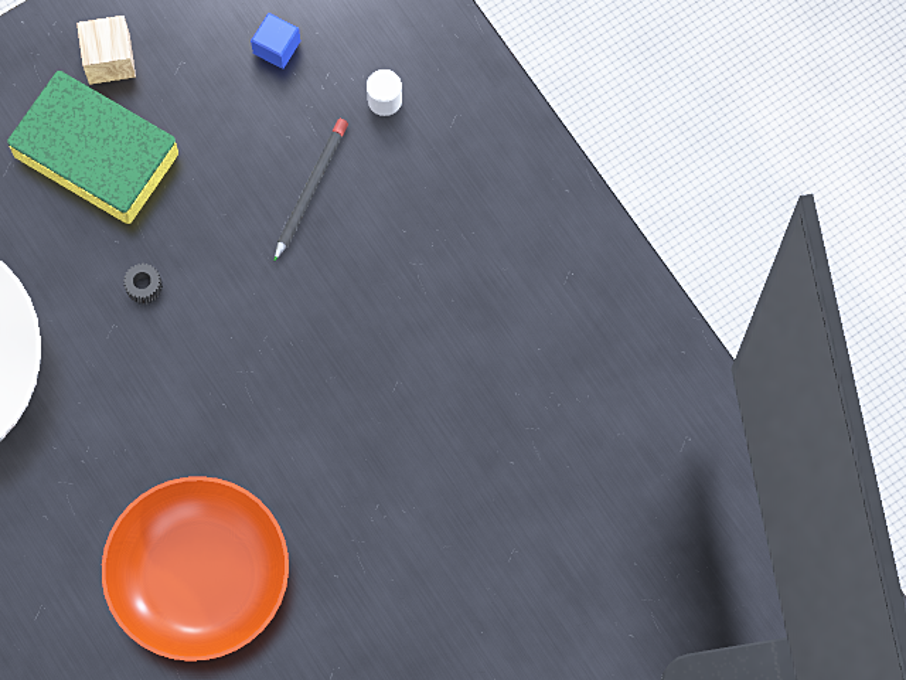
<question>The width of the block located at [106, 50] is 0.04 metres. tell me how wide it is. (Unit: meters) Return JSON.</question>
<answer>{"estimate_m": 0.04}</answer>
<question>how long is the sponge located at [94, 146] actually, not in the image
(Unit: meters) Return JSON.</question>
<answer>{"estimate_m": 0.11}</answer>
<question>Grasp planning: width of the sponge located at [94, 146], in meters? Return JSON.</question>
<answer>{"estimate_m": 0.08}</answer>
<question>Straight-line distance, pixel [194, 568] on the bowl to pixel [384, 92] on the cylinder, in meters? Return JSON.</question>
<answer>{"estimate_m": 0.4}</answer>
